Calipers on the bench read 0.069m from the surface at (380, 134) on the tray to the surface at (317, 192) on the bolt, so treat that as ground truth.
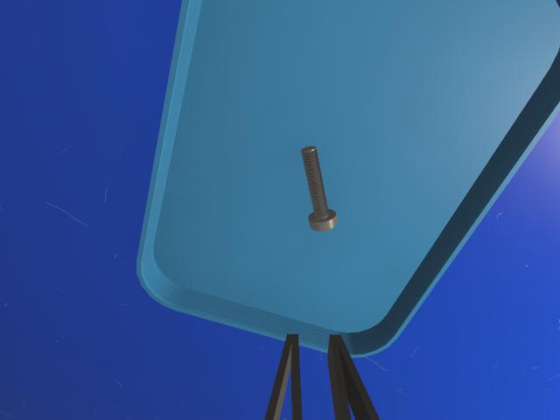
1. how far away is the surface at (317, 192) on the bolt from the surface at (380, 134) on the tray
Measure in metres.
0.069m
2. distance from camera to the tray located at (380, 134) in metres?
0.266m
